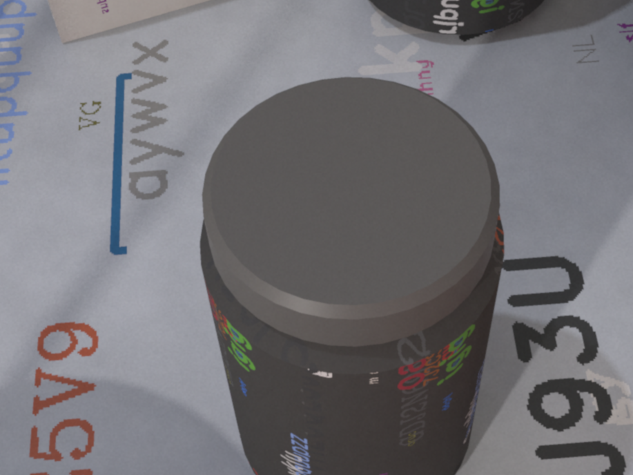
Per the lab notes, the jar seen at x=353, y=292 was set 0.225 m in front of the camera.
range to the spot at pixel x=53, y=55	0.425 m.
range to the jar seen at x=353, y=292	0.225 m.
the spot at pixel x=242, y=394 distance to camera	0.276 m.
